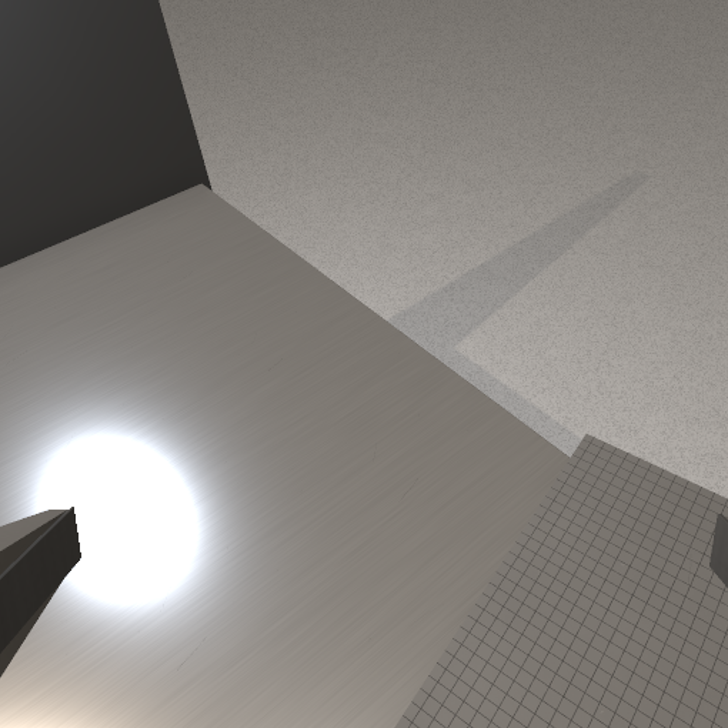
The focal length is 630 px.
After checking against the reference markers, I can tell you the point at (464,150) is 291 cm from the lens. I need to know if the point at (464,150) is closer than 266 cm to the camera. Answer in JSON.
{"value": false}
